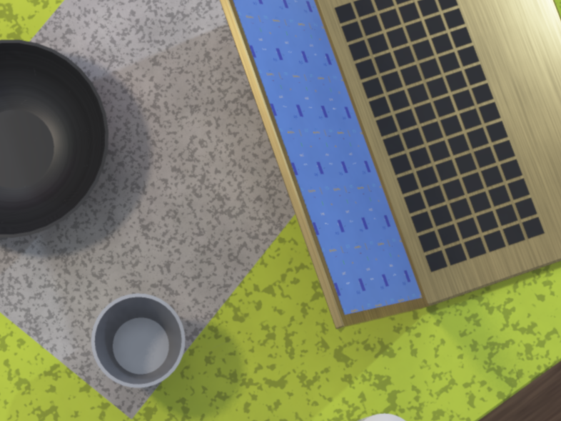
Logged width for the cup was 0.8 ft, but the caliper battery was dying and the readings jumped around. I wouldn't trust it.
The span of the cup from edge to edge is 0.3 ft.
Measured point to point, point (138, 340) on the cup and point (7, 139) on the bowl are 0.7 ft apart.
